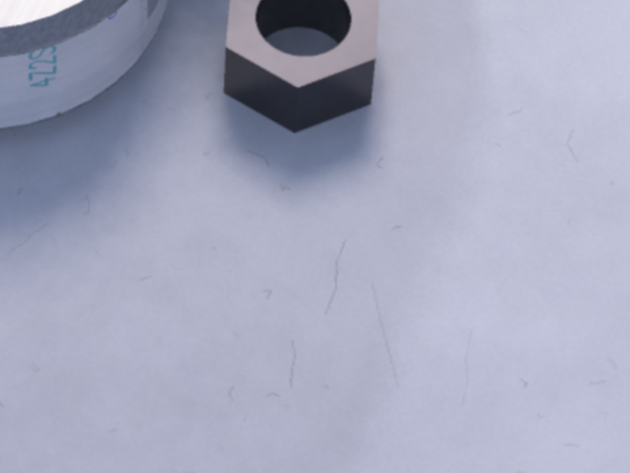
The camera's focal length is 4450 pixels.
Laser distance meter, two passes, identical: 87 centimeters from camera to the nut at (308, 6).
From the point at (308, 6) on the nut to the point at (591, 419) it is 10 centimeters.
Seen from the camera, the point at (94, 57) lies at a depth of 85 centimeters.
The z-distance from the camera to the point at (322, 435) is 82 centimeters.
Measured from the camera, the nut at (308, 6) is 87 centimeters away.
